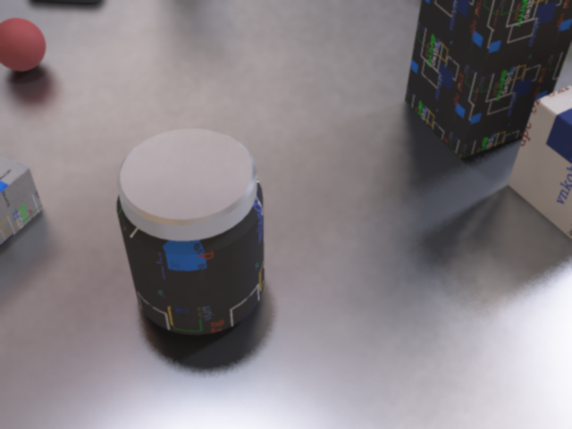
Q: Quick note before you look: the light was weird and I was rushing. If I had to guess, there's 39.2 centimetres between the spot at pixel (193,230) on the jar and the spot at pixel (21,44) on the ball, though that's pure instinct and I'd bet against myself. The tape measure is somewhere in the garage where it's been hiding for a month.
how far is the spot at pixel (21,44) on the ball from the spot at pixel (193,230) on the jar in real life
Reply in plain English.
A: ~29.1 centimetres
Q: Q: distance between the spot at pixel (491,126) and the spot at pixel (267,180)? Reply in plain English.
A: It's about 15.9 centimetres.
